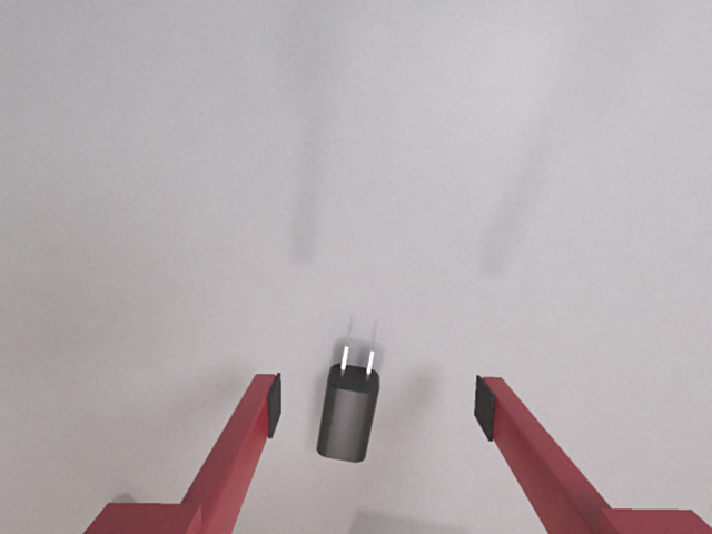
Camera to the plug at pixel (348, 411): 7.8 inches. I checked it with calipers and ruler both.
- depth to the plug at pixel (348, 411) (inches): 7.8
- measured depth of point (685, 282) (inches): 7.7
